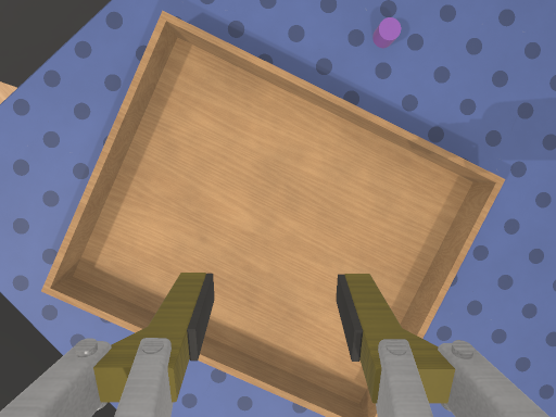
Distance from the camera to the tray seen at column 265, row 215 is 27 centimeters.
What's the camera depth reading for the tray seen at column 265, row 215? 27 centimeters.
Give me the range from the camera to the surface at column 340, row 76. 26.5 centimeters.
